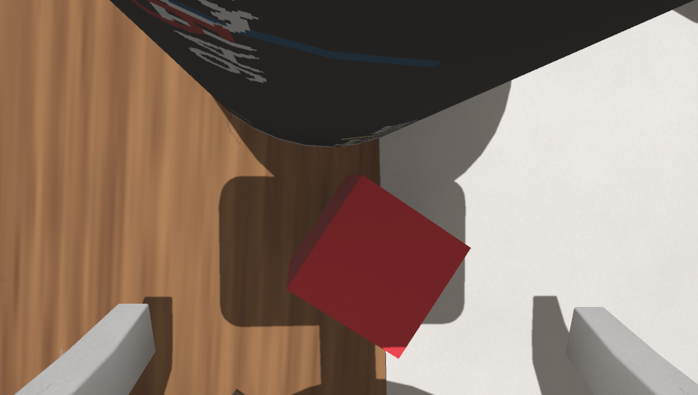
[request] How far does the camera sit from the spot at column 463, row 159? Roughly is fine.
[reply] 12 centimetres
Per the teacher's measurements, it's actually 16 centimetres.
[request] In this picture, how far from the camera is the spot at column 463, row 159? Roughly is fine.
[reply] 16 centimetres
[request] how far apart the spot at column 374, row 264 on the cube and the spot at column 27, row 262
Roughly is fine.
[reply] 11 centimetres
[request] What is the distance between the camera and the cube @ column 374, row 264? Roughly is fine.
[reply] 12 centimetres
